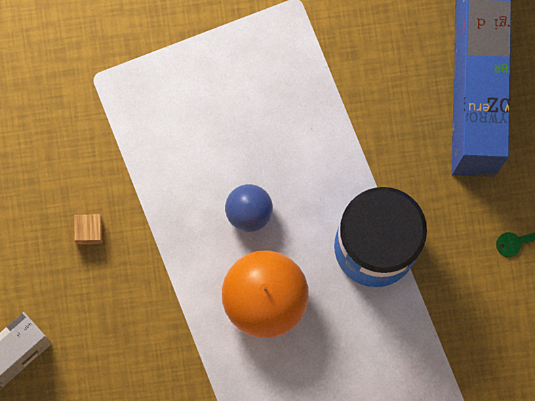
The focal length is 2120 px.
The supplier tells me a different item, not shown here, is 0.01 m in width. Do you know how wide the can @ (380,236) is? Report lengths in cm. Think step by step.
Distance from the camera ≈ 179.8 cm
Edges: (342, 218), (418, 256)
Apparent size = √((418 - 342)² + (256 - 218)²) = 85 px
Actual size = distance from the camera × apparent size / focal length = 179.8 × 85 / 2120 = 7.2 cm
